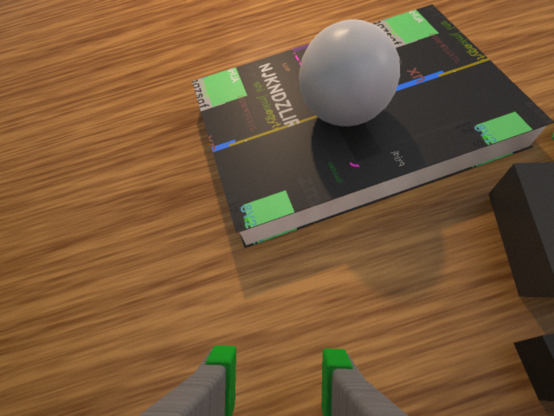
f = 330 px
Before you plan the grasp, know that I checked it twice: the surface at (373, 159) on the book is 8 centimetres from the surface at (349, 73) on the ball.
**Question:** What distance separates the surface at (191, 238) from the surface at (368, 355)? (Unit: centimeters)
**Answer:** 18 centimetres

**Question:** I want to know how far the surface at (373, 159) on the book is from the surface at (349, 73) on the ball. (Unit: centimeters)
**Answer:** Straight line: 8 centimetres.

